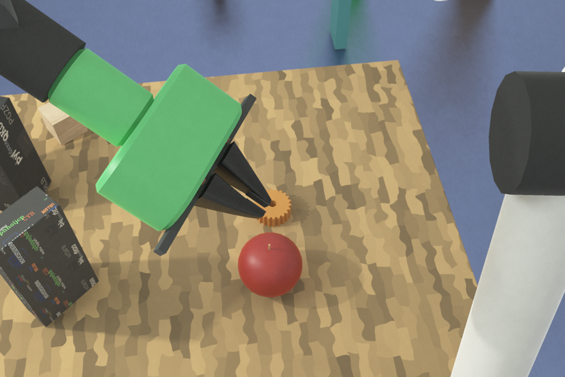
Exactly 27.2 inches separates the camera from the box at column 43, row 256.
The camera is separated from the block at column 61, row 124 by 36.2 inches.
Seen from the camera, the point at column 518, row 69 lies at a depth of 85.9 inches.
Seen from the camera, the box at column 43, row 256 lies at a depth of 27.2 inches.
